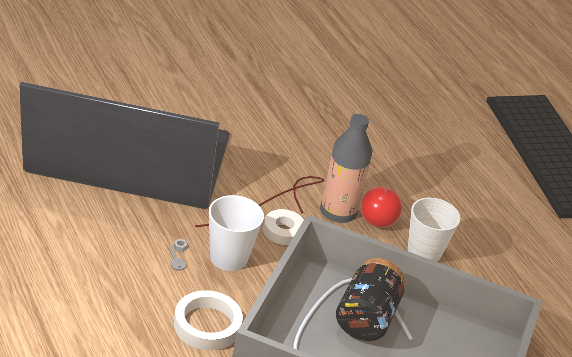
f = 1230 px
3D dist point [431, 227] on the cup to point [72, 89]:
2.4 ft
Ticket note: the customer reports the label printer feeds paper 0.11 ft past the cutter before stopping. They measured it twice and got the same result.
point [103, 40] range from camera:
8 ft
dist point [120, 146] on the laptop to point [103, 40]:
1.6 ft
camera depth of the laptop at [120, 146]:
6.6 ft
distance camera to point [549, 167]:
7.6 ft
